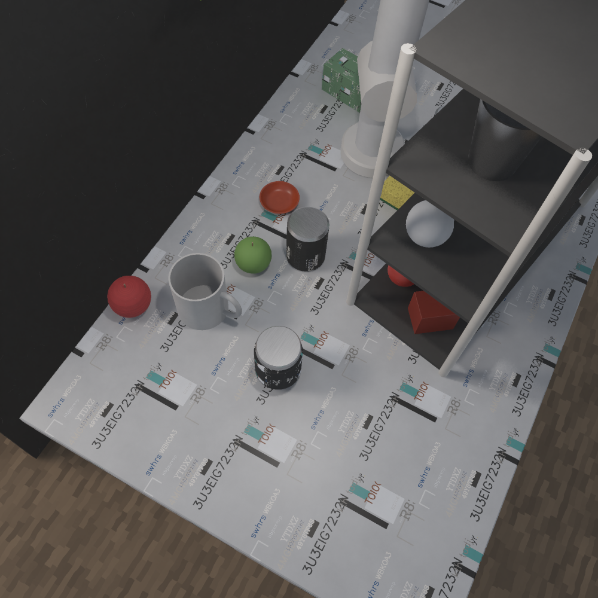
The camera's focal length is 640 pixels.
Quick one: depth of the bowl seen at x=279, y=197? about 49.9 inches
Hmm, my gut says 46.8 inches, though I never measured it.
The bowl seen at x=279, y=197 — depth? about 49.9 inches
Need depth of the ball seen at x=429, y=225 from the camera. about 37.1 inches
